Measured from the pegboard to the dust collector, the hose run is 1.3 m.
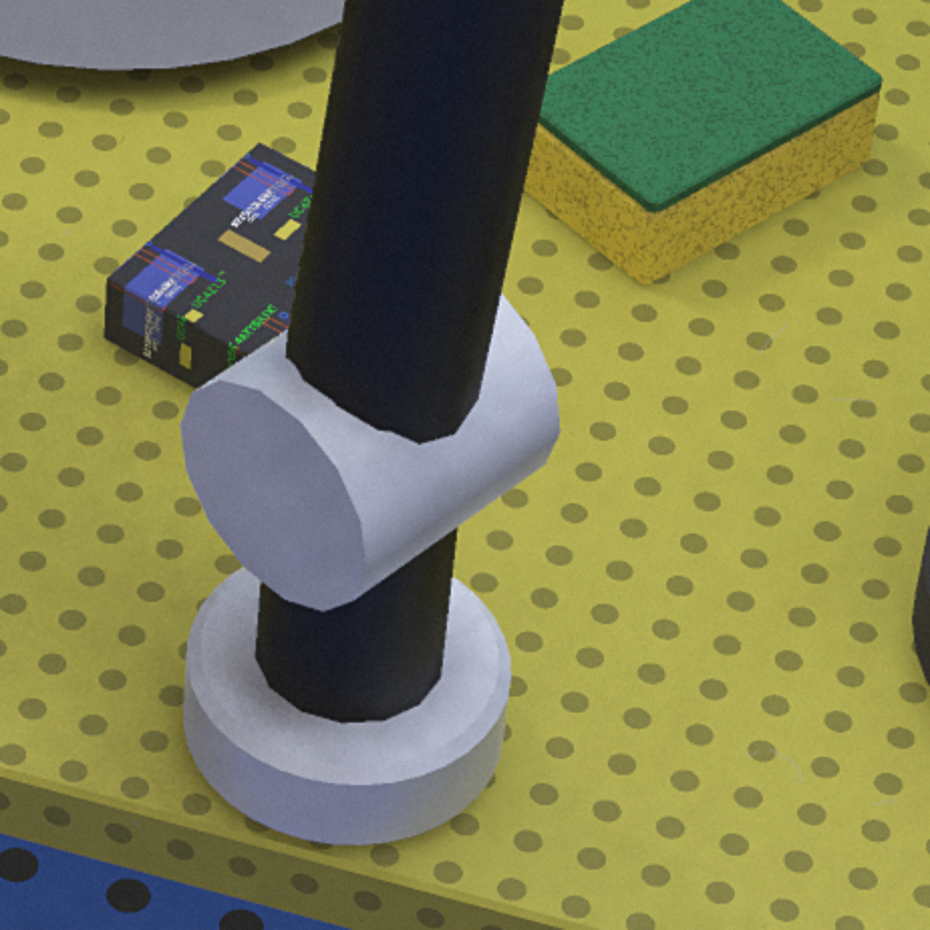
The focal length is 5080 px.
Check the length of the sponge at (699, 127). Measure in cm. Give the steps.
Distance ≈ 172.5 cm
Endpoints: (548, 207), (840, 45)
Size in pixels = √((840 − 548)² + (207 − 45)²) = 334 px
Real size = distance × size in pixels / focal length = 172.5 × 334 / 5080 = 11.3 cm
